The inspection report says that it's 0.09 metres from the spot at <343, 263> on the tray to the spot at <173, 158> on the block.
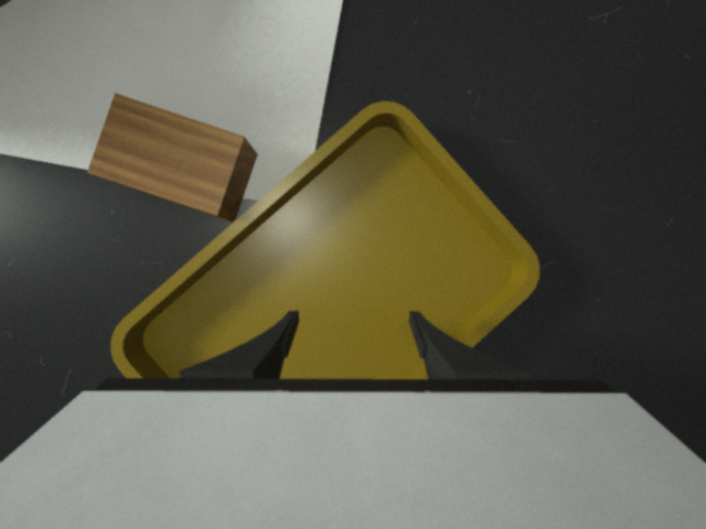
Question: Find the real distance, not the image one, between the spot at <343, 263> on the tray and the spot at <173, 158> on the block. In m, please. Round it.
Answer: 0.09 metres.

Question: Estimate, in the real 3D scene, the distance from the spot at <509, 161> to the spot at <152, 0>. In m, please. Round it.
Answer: 0.2 metres.

